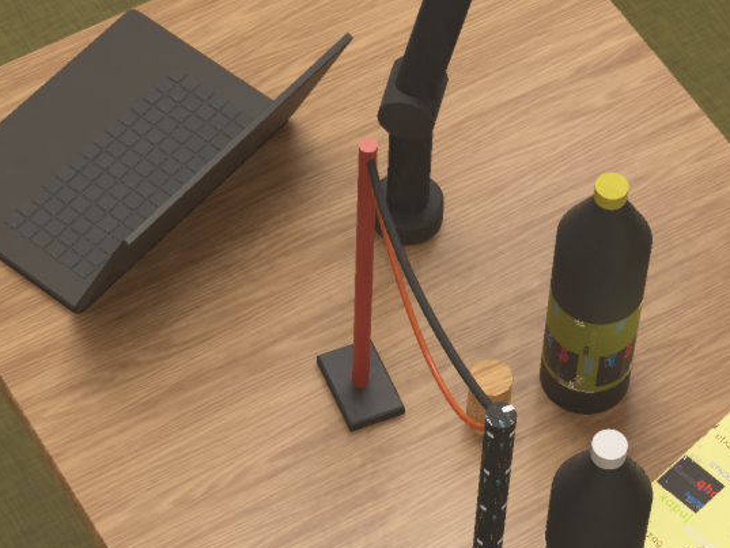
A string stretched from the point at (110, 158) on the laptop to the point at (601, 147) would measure 1.7 feet.
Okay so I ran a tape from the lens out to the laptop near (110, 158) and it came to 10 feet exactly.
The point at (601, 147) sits 10.1 feet from the camera.
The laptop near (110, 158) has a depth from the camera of 10 feet.
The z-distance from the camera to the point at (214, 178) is 9.6 feet.
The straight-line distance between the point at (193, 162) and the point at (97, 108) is 0.4 feet.
